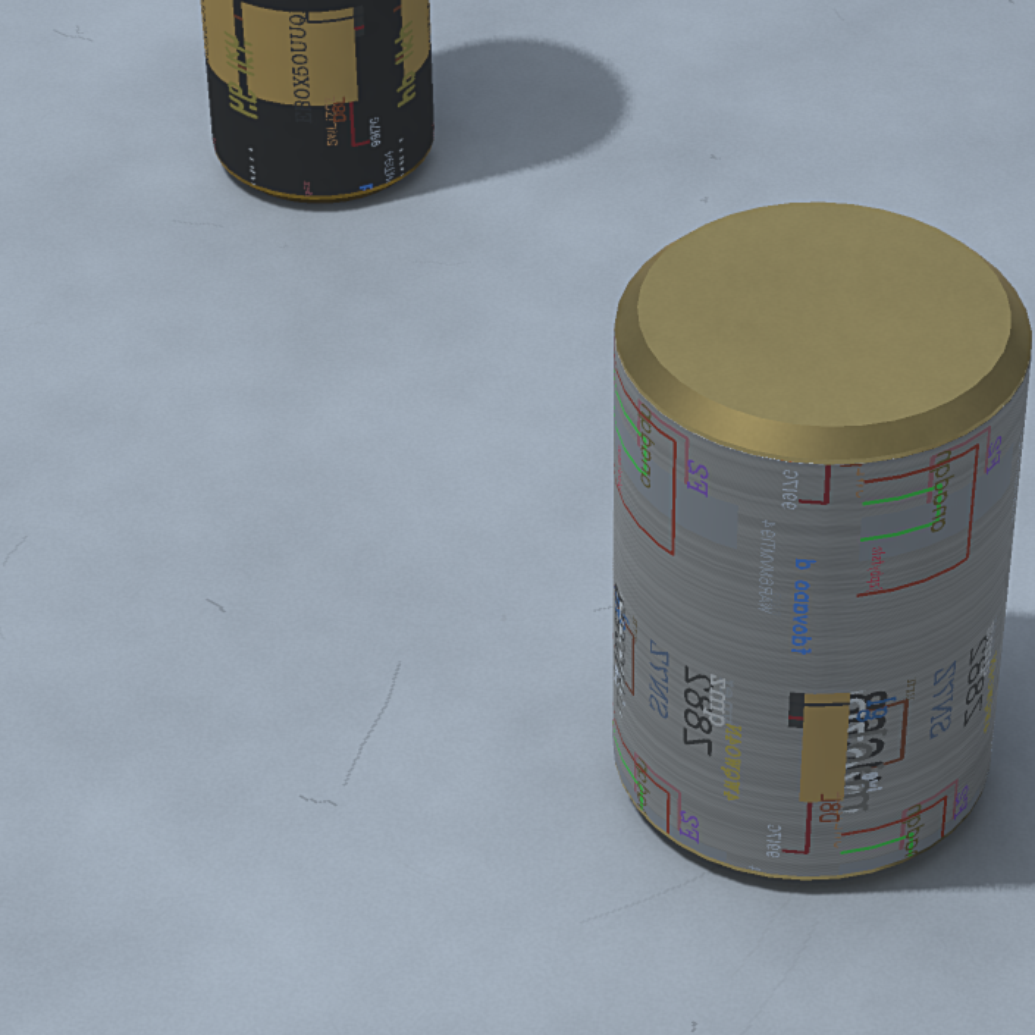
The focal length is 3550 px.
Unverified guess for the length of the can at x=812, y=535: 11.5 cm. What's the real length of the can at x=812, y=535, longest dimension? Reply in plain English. The overall length of the can at x=812, y=535 works out to 12.6 cm.
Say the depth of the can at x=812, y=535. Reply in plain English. Along the camera's viewing axis, the can at x=812, y=535 is 61.3 cm out.
